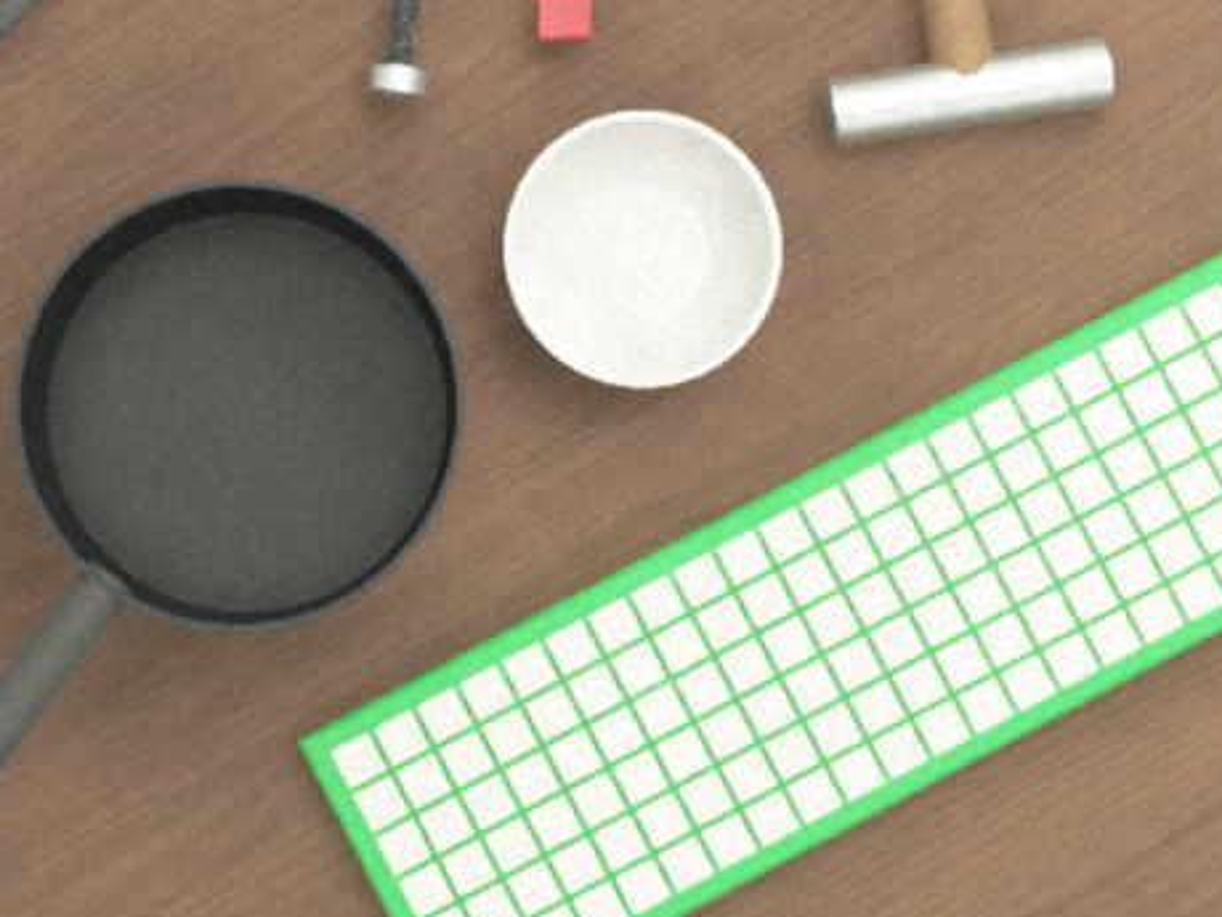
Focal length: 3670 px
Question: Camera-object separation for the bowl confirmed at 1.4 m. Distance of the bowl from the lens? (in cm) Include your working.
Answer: Depth = 140.0 cm, as given
So the depth is 140.0 cm.
